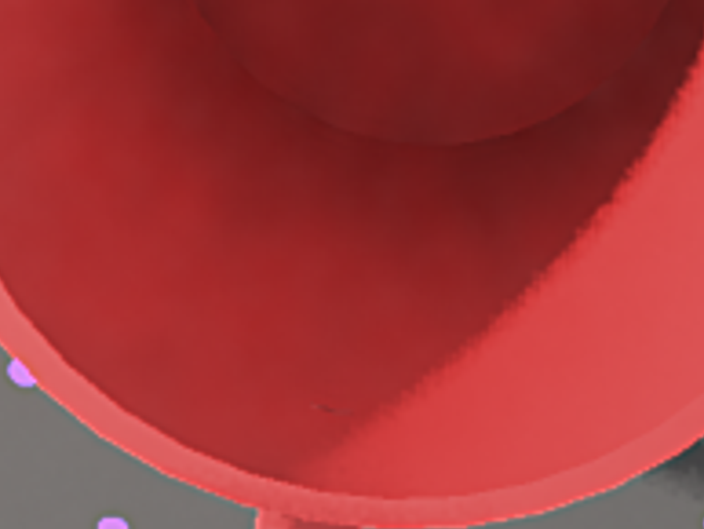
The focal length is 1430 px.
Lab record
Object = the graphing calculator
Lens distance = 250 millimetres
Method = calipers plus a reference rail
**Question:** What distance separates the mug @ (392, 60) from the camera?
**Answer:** 185 millimetres

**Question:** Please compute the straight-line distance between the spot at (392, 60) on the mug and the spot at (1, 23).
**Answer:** 73 millimetres

